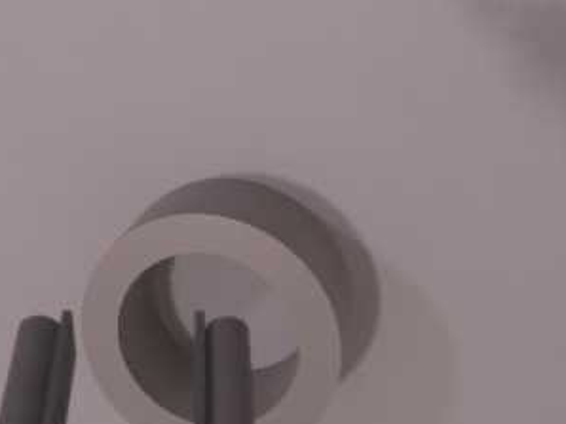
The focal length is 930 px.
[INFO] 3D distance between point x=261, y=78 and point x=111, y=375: 140 millimeters
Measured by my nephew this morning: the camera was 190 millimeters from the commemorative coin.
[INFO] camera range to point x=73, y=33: 397 millimeters
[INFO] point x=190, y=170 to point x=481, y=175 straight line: 123 millimeters
